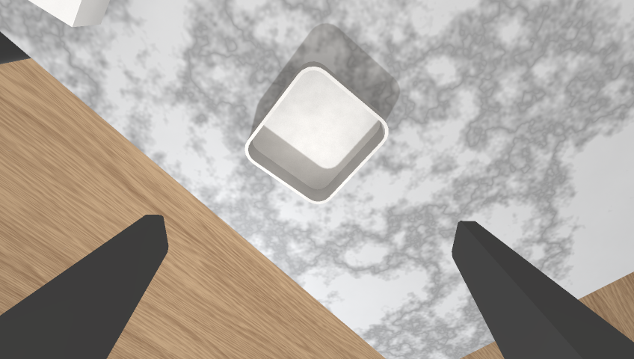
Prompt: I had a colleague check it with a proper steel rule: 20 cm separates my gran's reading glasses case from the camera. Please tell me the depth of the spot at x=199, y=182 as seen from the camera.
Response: 39.8 cm.

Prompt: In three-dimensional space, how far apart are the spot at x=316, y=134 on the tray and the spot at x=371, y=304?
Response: 26.5 cm.

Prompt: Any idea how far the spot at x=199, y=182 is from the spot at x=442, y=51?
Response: 29.2 cm.

